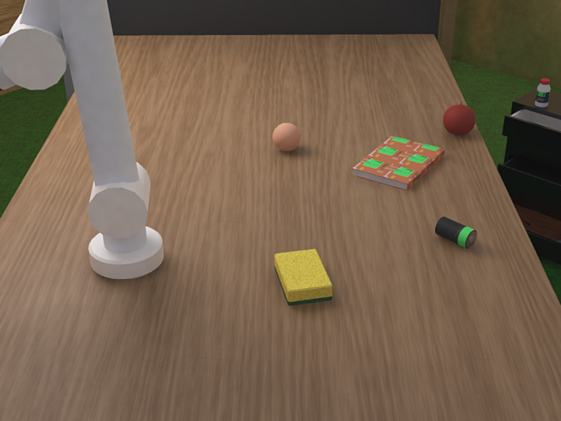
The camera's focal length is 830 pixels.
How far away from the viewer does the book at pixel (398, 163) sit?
It's 1.601 meters away.
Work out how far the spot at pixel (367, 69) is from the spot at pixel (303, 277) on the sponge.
They're about 0.961 meters apart.
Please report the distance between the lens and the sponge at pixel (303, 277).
Maybe 1.25 meters.
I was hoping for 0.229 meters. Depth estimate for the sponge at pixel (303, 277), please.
It's about 1.25 meters away.
